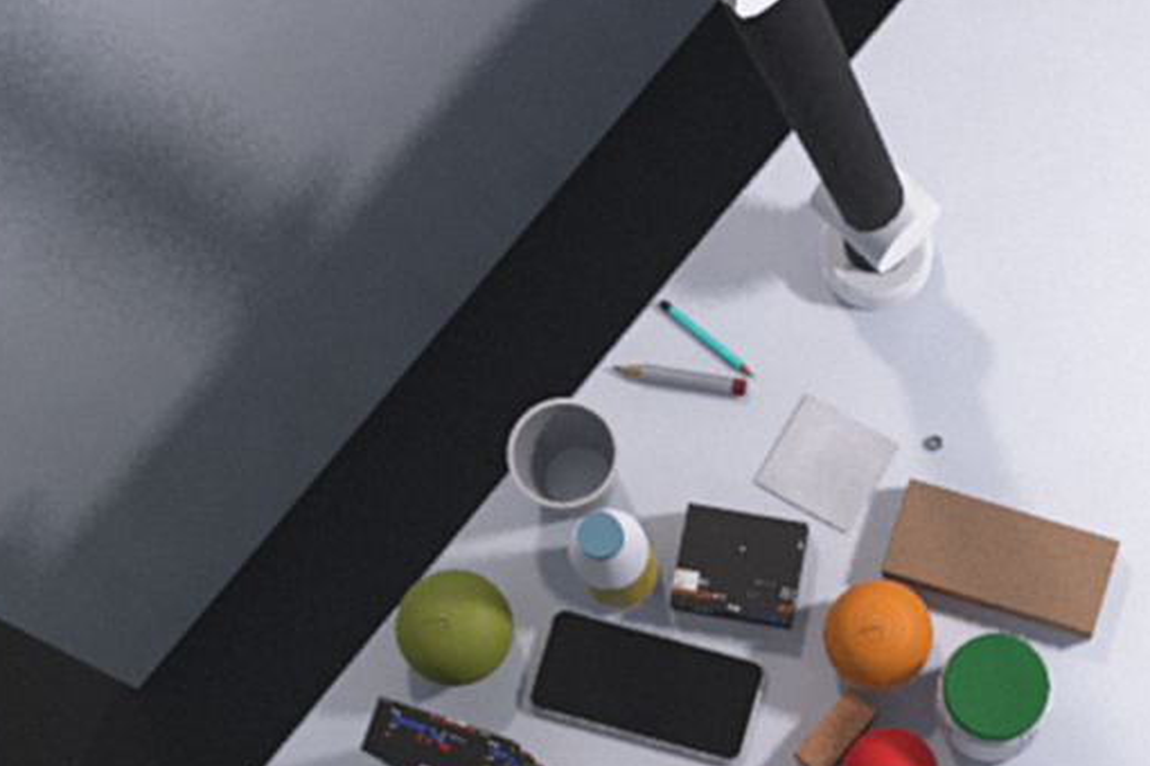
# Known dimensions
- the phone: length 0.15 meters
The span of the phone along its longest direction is 0.15 meters.
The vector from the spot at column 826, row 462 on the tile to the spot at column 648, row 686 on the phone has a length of 0.2 meters.
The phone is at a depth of 1.8 meters.
